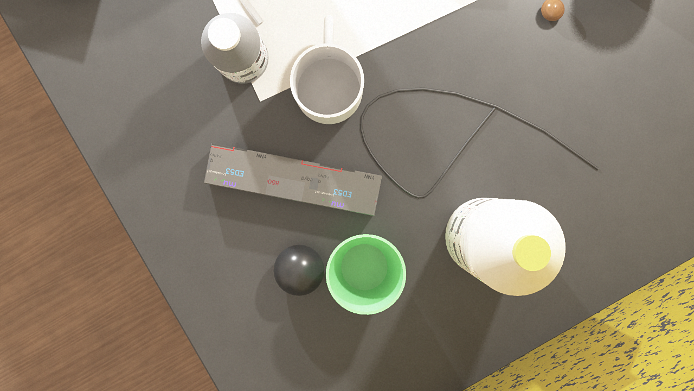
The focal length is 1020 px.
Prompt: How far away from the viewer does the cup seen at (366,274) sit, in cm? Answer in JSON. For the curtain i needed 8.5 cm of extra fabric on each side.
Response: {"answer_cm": 116.6}

